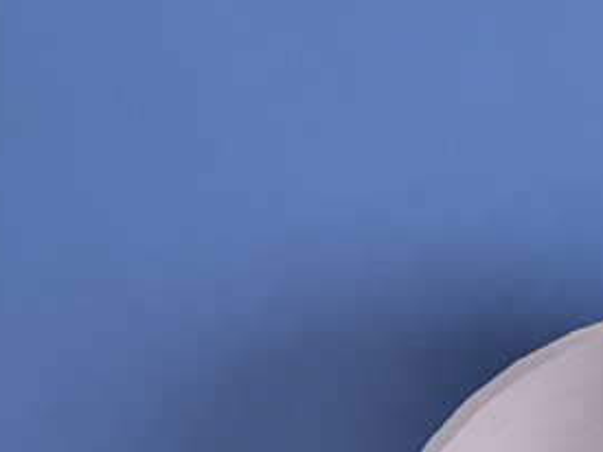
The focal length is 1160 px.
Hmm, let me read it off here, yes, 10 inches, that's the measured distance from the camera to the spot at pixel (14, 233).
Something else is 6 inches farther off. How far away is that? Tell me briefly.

That would be 16 inches.

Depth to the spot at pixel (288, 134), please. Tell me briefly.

The camera is 9 inches from the spot at pixel (288, 134).

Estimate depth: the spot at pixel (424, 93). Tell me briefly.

That's 9 inches.

